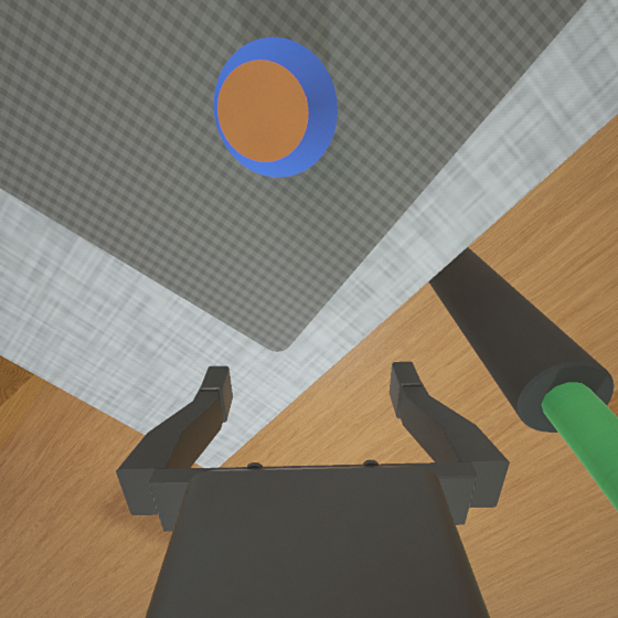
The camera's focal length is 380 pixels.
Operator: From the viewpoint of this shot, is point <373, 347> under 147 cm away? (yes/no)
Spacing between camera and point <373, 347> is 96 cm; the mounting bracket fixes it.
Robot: Yes.
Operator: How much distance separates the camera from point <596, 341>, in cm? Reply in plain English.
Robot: The distance from the camera to point <596, 341> is 95 cm.
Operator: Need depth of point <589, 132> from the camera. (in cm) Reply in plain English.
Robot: Point <589, 132> sits 21 cm from the camera.
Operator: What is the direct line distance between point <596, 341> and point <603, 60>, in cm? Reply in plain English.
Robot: In the real scene, point <596, 341> and point <603, 60> are separated by 96 cm, point to point.
